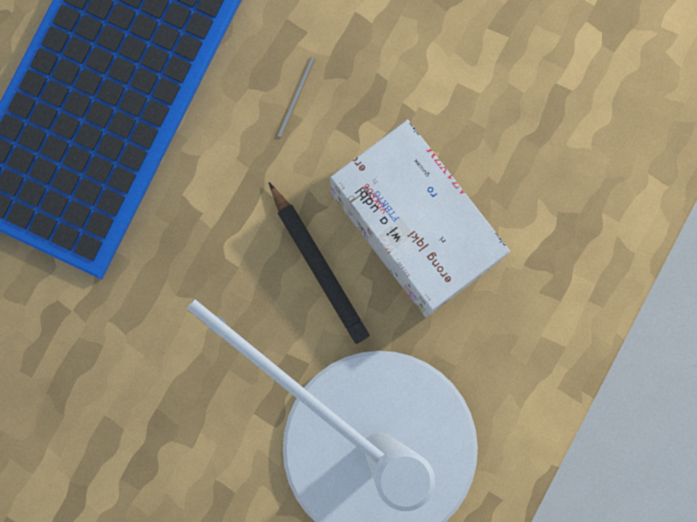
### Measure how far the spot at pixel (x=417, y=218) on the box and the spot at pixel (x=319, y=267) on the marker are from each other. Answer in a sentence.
Measured in 3D, the distance from the spot at pixel (x=417, y=218) on the box to the spot at pixel (x=319, y=267) on the marker is 4 inches.

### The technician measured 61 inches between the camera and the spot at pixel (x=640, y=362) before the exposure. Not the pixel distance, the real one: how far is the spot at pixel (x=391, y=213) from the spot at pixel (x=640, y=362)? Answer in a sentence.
The distance from the spot at pixel (x=391, y=213) to the spot at pixel (x=640, y=362) is 33 inches.

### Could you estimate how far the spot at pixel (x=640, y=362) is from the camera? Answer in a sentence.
The spot at pixel (x=640, y=362) is at a depth of 61 inches.

